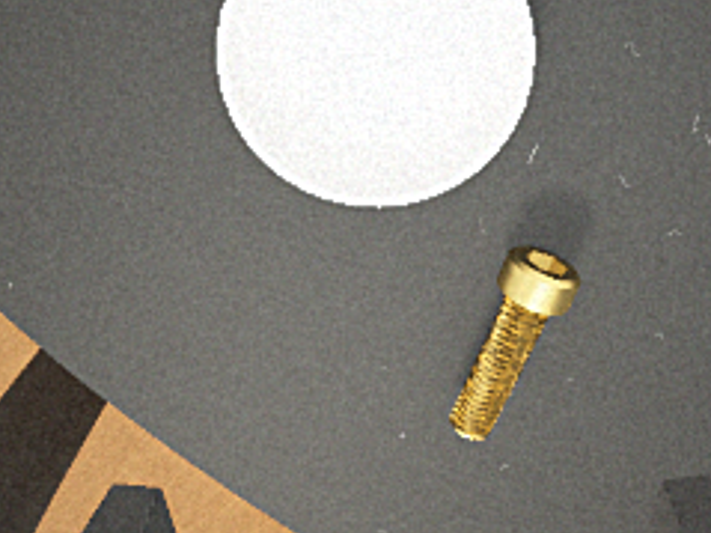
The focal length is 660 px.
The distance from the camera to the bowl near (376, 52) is 8.8 in.
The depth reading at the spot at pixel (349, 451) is 12.3 in.
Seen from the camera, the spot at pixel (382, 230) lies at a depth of 10.2 in.
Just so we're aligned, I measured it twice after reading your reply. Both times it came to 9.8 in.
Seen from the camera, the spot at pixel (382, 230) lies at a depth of 9.8 in.
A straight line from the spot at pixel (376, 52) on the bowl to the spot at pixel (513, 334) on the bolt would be 4.5 in long.
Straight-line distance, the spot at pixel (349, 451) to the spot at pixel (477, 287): 4.1 in.
